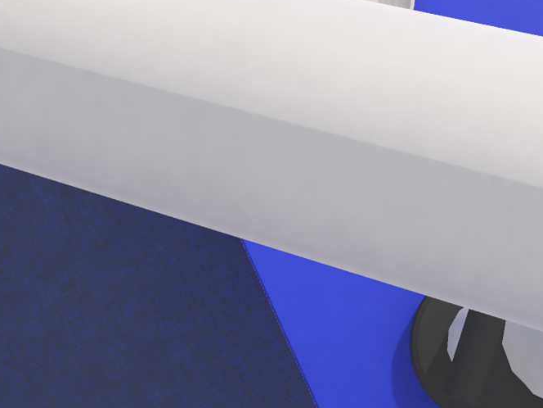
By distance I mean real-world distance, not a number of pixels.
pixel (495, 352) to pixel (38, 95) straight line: 0.467 m
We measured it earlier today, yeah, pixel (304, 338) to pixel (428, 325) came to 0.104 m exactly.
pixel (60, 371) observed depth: 1.788 m
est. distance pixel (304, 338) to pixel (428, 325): 0.104 m
